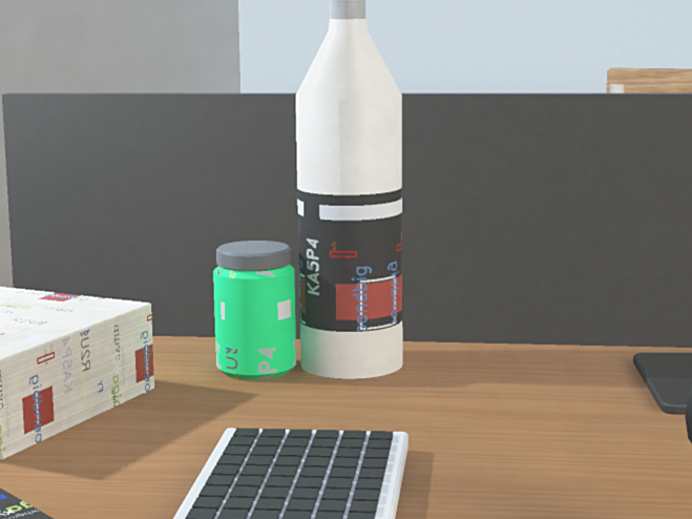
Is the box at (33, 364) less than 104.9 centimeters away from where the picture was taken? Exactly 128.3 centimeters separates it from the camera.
No
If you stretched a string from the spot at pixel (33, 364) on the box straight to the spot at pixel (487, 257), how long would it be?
92.2 centimeters
